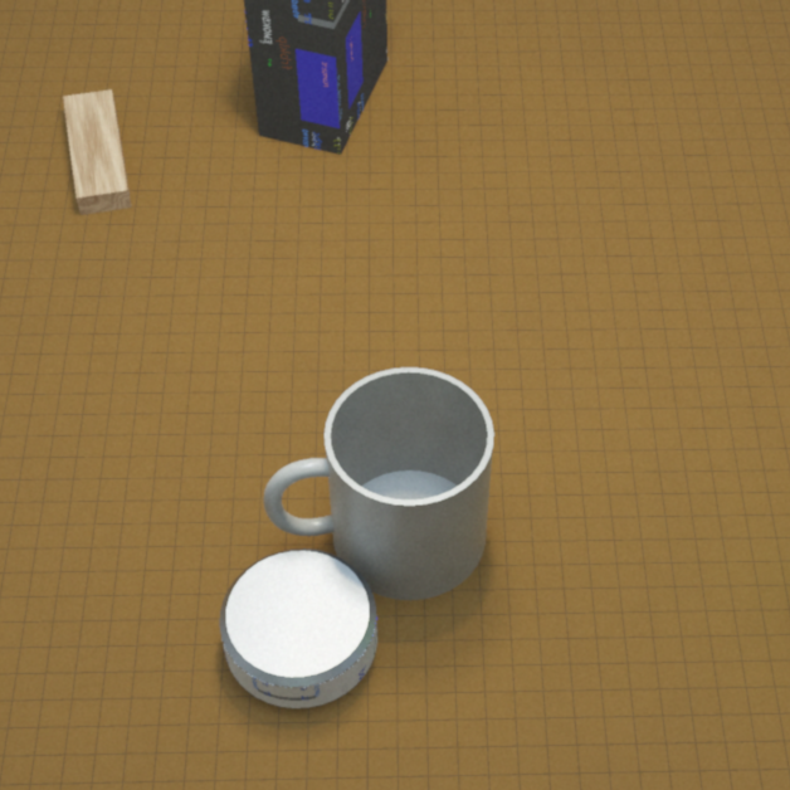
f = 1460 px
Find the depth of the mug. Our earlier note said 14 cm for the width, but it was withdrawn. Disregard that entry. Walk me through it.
Physical span ≈ 10.6 cm
Endpoints: (326, 425), (484, 532)
Span in the image = √((484 - 326)² + (532 - 425)²) = 191 px
Depth = focal length · physical span / span in the image = 1460 · 10.6 / 191 = 81.0 cm
